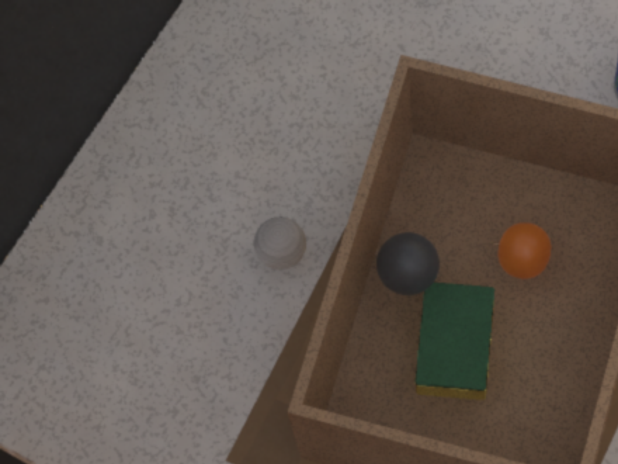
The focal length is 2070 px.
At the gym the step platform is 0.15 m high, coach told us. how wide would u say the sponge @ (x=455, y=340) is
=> 0.07 m
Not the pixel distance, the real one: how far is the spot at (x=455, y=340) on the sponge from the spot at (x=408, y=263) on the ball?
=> 0.1 m
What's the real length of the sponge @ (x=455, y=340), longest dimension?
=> 0.12 m
